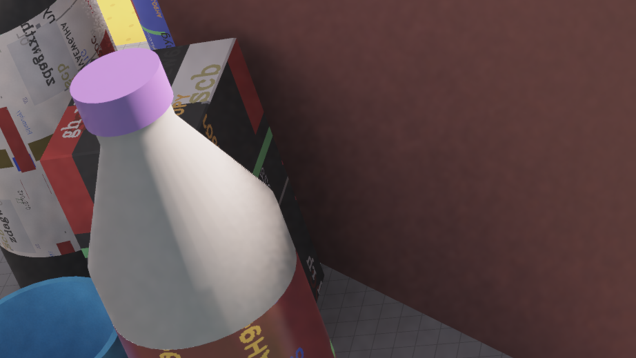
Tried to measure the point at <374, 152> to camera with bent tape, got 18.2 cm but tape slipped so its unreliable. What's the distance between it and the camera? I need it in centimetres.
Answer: 69.8
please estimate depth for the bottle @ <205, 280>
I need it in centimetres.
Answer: 55.5
